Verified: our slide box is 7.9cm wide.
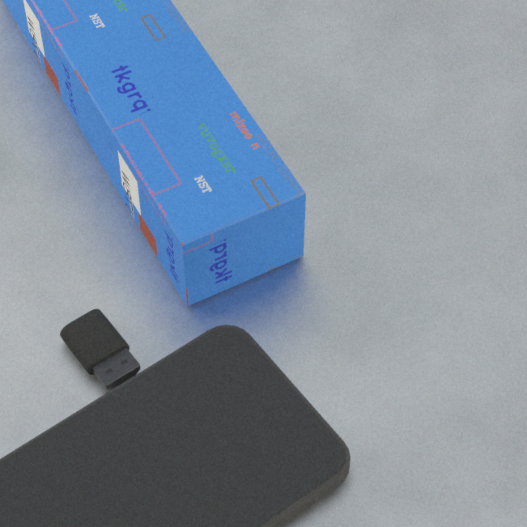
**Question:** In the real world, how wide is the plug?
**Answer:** ~1.7cm.

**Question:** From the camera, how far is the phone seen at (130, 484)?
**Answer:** ~45.7cm.

